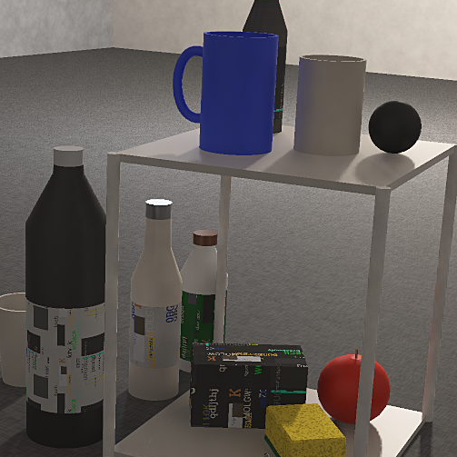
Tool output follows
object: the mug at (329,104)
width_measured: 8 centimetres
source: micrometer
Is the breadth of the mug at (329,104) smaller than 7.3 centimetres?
Nope.
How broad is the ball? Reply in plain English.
6.3 centimetres wide.
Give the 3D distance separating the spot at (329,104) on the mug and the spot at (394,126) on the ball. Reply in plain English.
It comes to 8.6 centimetres.
